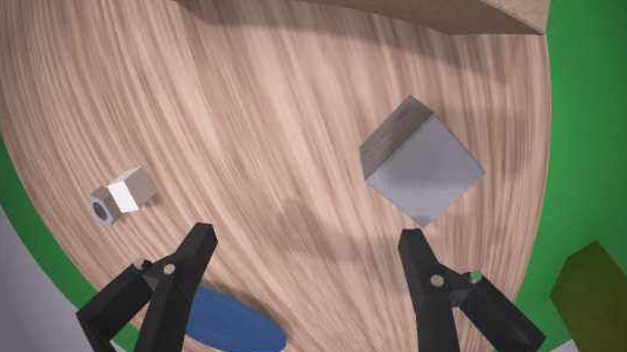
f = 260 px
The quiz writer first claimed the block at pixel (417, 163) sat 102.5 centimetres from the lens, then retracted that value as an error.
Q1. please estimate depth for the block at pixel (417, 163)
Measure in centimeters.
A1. 10.5 centimetres

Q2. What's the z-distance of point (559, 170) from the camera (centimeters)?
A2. 79 centimetres

